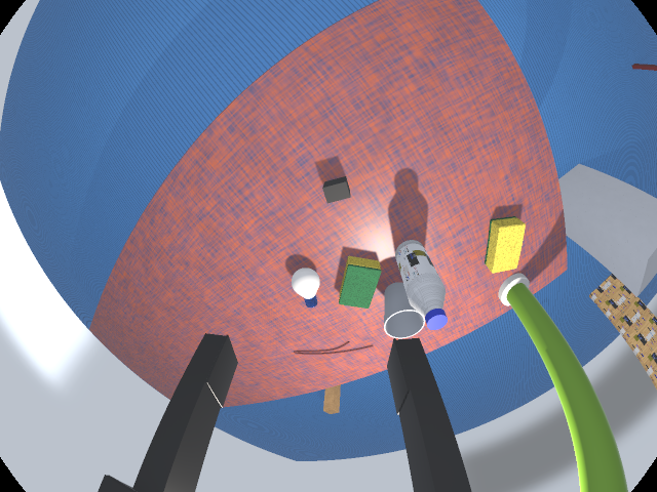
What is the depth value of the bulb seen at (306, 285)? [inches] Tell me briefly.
Estimated at 17.6in.

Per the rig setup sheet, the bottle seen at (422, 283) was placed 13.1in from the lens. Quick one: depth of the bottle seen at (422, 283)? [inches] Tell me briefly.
Depth: 13.1in.

